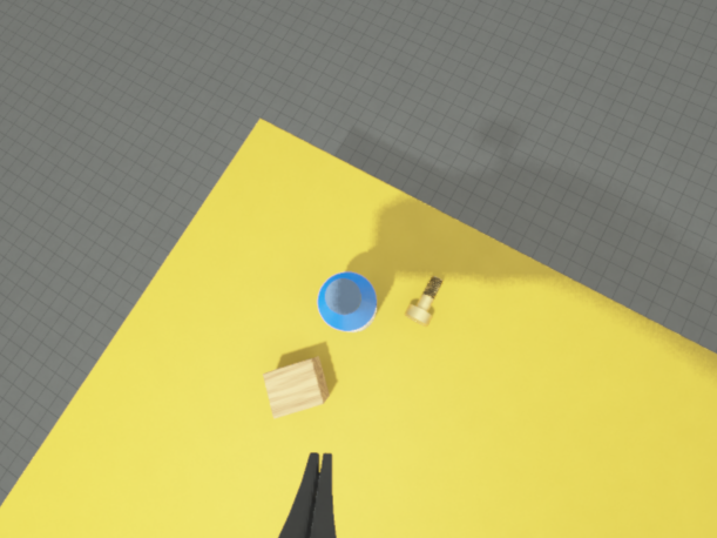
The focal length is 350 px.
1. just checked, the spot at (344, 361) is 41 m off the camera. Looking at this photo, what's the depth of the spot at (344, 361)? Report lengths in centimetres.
41 m can't be right. It looks like about 41.1 cm.
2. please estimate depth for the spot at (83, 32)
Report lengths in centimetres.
Depth: 152.4 cm.
